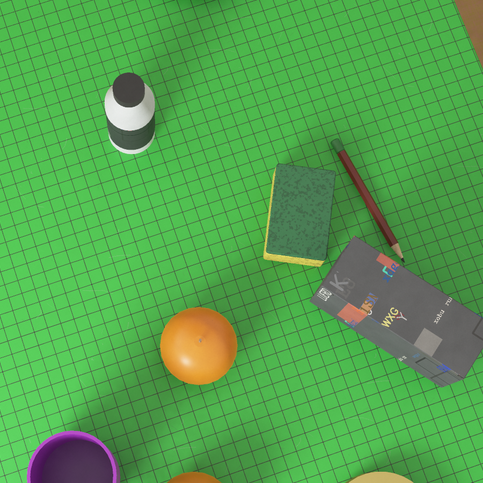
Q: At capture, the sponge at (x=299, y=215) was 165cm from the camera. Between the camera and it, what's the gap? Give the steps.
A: Depth ≈ 165.0 cm, as given
So the depth is 165.0 cm.
